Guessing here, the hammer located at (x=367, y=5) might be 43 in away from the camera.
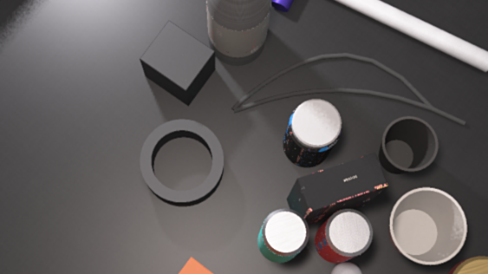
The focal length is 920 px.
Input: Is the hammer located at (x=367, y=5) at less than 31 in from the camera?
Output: no
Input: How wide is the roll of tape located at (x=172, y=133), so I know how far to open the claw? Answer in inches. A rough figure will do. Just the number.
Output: 4
